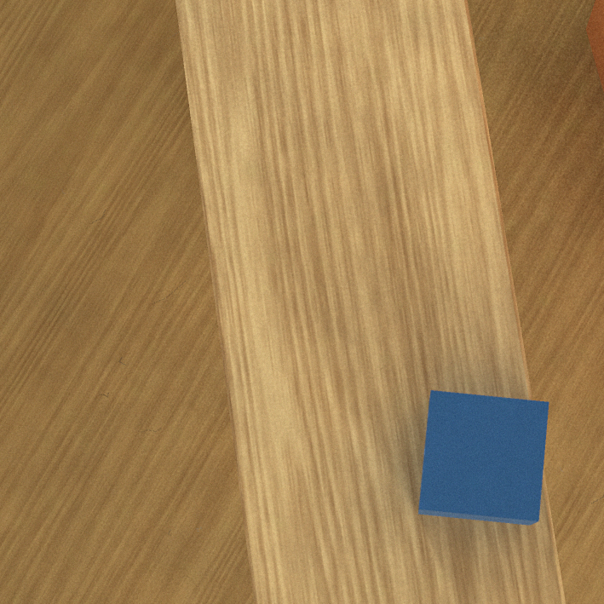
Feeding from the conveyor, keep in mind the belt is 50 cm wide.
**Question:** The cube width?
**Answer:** 2.9 cm

